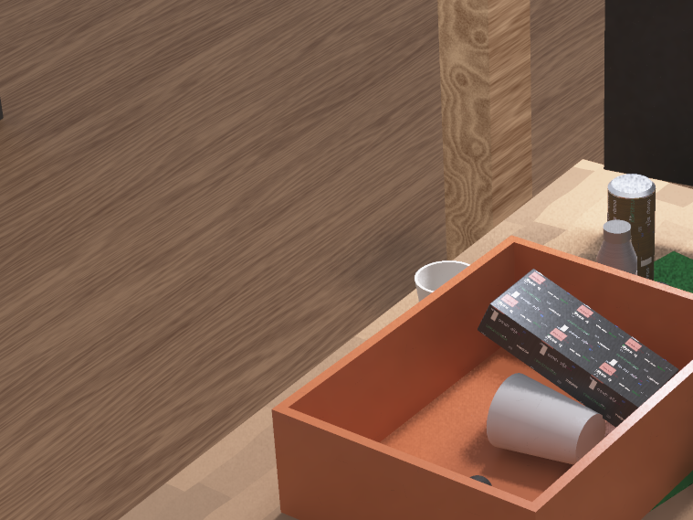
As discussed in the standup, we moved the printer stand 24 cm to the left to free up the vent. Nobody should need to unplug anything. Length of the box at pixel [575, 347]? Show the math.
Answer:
Distance ≈ 221.0 cm
Opposite edges: (501, 295), (647, 398)
Apparent size = √((647 - 501)² + (398 - 295)²) = 179 px
Focal length ≈ 2230 px
Real size = distance × apparent size / focal length = 221.0 × 179 / 2230 = 17.7 cm
